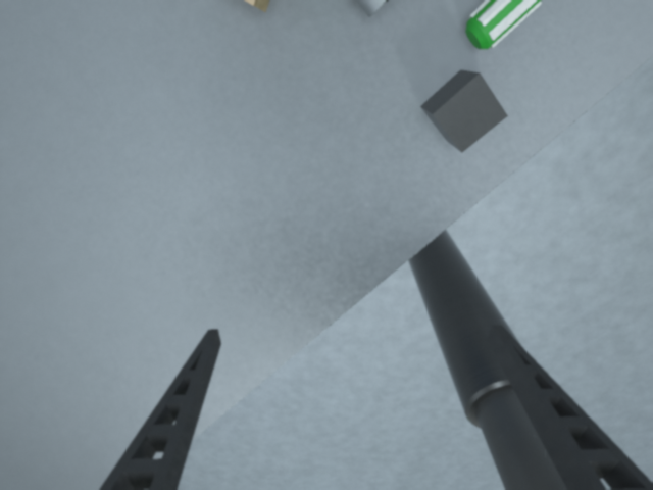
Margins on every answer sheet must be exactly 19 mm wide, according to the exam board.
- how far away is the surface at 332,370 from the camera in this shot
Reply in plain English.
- Roughly 1696 mm.
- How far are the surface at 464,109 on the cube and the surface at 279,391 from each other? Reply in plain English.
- The distance is about 1843 mm.
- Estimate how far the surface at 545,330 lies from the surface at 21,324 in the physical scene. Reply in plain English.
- Approximately 1821 mm.
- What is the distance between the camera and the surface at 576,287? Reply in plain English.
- 1420 mm or so.
